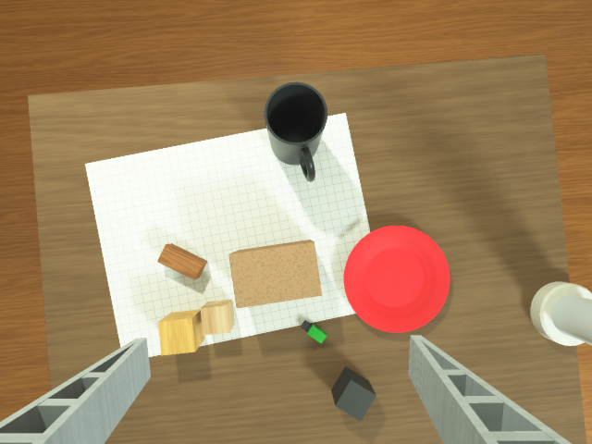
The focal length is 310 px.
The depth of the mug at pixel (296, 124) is 18 inches.
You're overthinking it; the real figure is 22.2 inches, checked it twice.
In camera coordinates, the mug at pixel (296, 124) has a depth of 22.2 inches.
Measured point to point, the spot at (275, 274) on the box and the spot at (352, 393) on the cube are 9.7 inches apart.
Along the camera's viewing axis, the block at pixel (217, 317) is 20.2 inches out.
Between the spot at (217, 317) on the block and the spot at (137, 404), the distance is 9.2 inches.
